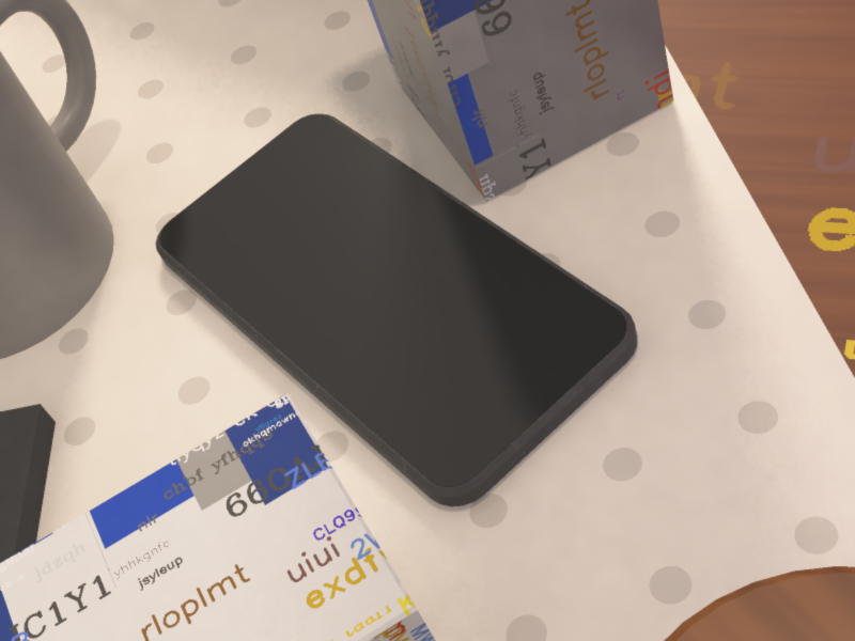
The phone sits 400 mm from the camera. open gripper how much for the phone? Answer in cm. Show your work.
Depth ~ 40.0 cm (given)
Endpoints: (309, 391), (471, 208)
Apparent size = sqrt((471 - 309)**2 + (391 - 208)**2) = 244 px
Focal length ~ 1360 px
Actual size = depth * apparent size / focal length = 40.0 * 244 / 1360 = 7.2 cm
